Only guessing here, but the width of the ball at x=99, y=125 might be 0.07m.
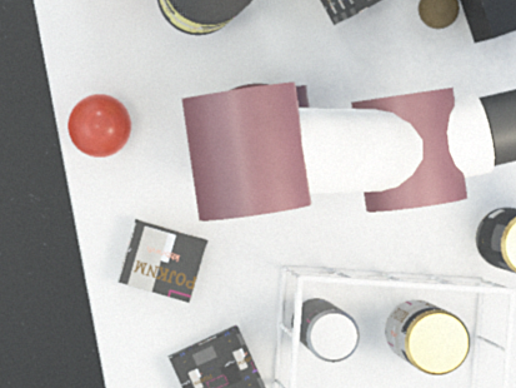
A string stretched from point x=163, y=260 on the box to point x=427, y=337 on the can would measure 0.29m.
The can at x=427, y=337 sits 1.7m from the camera.
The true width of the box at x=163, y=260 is 0.08m.
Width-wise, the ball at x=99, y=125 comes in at 0.06m.
